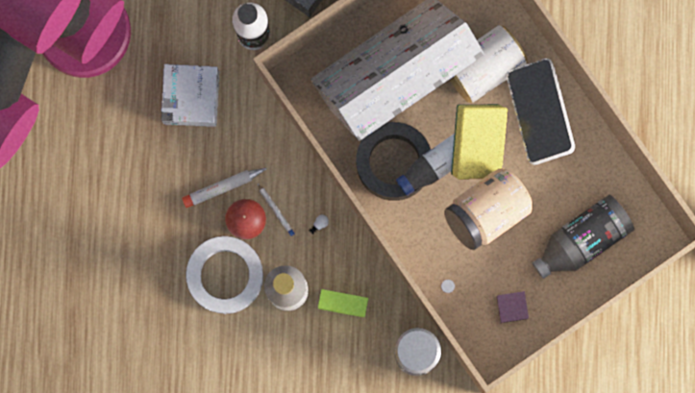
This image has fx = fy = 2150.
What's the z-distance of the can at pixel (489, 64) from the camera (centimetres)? 323 centimeters
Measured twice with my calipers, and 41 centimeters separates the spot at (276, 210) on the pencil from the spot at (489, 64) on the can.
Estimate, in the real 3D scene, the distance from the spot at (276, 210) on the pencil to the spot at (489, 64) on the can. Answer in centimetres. 41 centimeters
